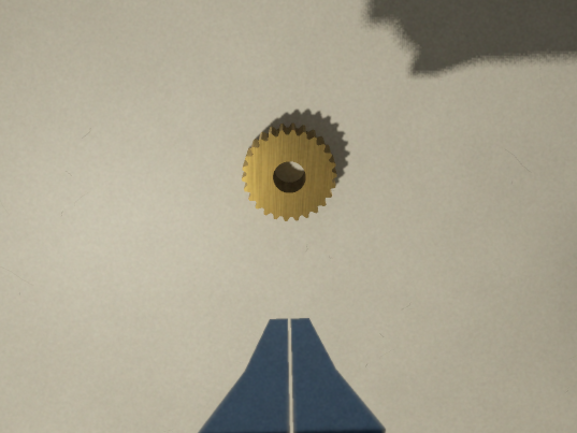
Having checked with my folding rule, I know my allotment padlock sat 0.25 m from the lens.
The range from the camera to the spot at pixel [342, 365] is 0.26 m.
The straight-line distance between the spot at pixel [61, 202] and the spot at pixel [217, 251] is 0.07 m.
